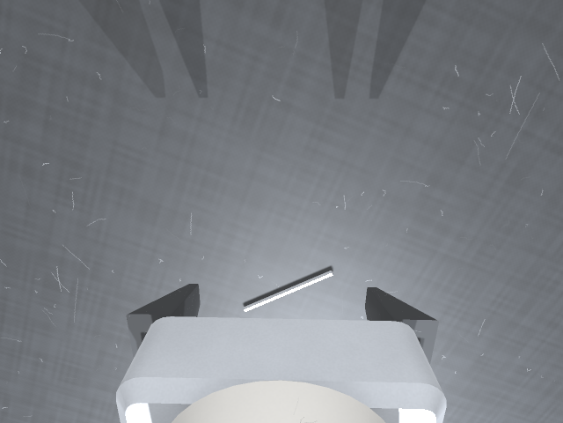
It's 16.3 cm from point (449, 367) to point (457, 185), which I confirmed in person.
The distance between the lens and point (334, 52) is 22.4 cm.
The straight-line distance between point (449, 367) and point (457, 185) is 16.3 cm.
